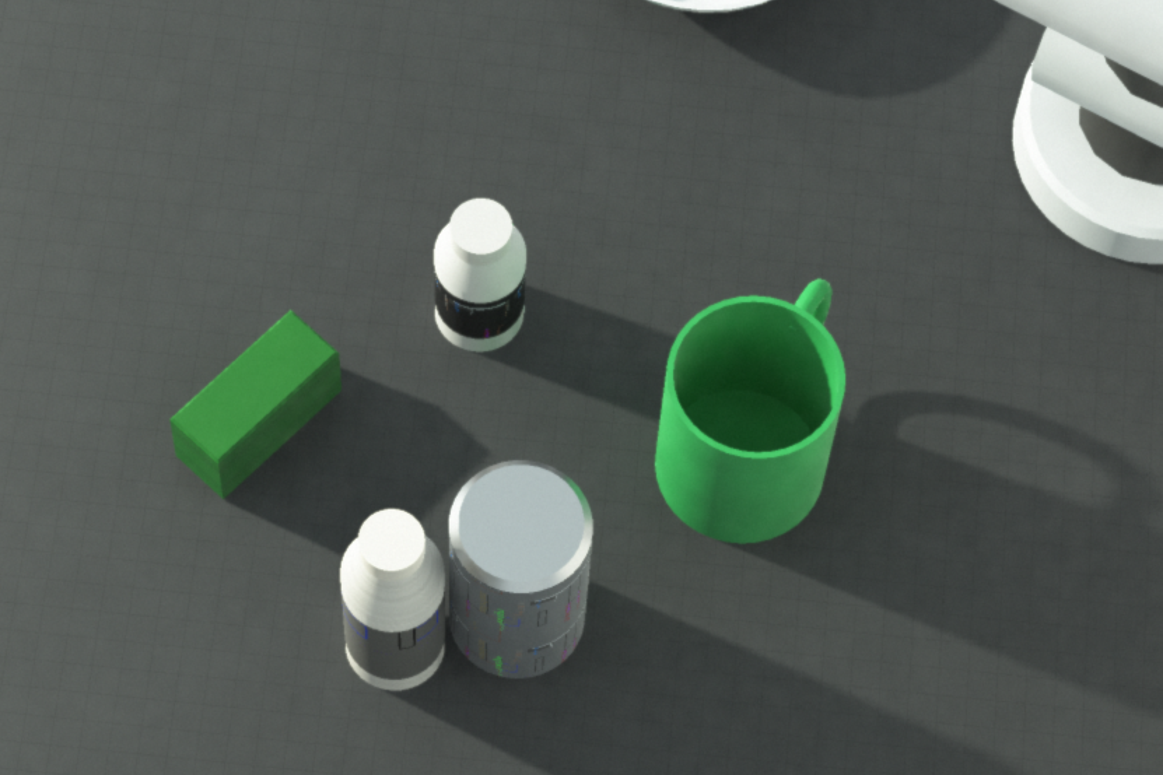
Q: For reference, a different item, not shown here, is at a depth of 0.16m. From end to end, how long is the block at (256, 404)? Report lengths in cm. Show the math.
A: Depth: about 181.6 cm
Edge pixels: (188, 467), (325, 341)
Span in pixels = sqrt((325 - 188)^2 + (467 - 341)^2) = 186 px
Focal length: about 3710 px
Real span = depth * span in pixels / focal length = 181.6 * 186 / 3710 = 9.1 cm
